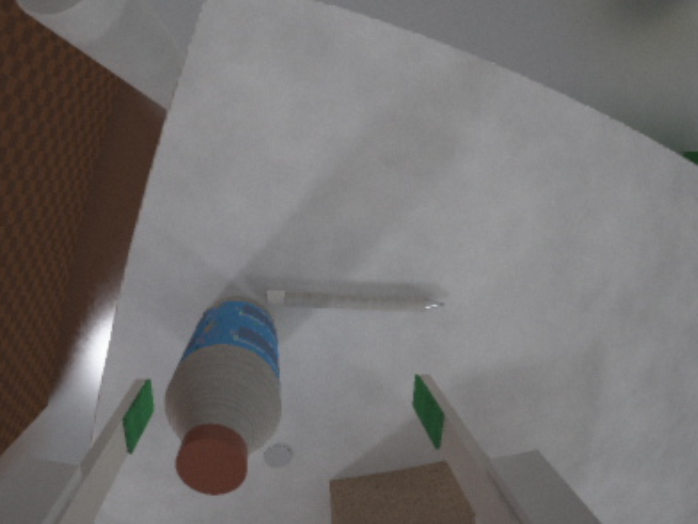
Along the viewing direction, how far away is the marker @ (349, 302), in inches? 13.9in.
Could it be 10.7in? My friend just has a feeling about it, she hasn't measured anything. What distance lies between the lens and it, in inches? 13.9in.
